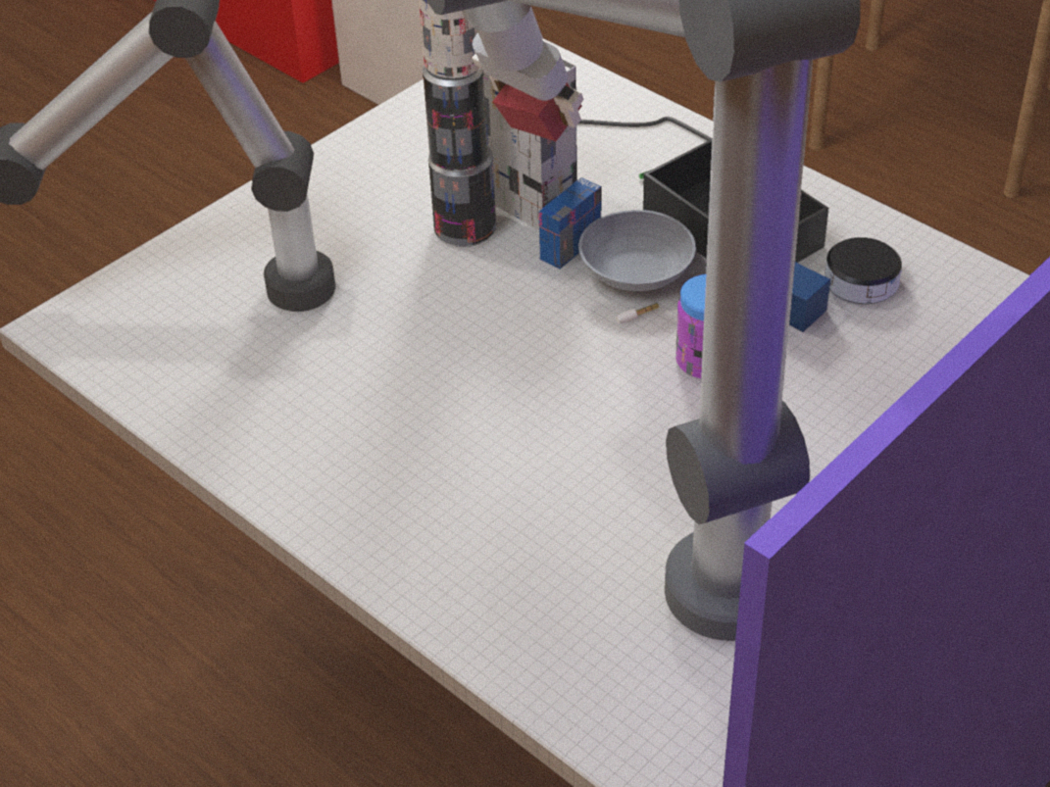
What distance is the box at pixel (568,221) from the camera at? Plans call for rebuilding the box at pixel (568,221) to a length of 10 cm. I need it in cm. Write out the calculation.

Physical span: about 10.6 cm
Edge pixels: (541, 260), (590, 182)
Span in the image = sqrt((590 - 541)^2 + (260 - 182)^2) = 92 px
Focal length: about 1700 px
Distance = focal length * physical span / span in the image = 1700 * 10.6 / 92 = 195.9 cm
